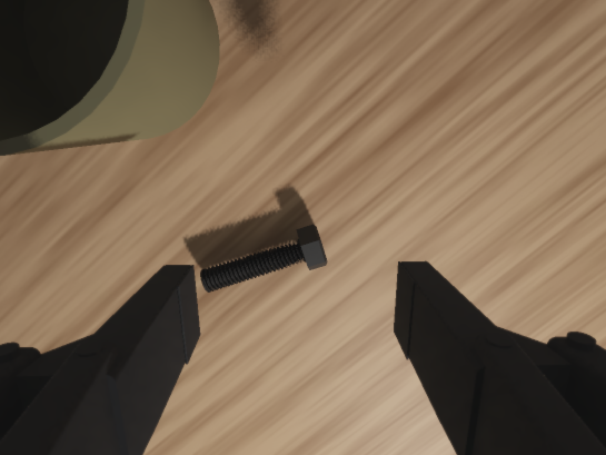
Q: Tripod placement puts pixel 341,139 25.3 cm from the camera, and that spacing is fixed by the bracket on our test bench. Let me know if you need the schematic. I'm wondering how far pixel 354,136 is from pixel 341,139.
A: 0.8 cm
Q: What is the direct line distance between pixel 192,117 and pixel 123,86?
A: 12.8 cm
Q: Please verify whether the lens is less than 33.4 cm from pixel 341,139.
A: Yes
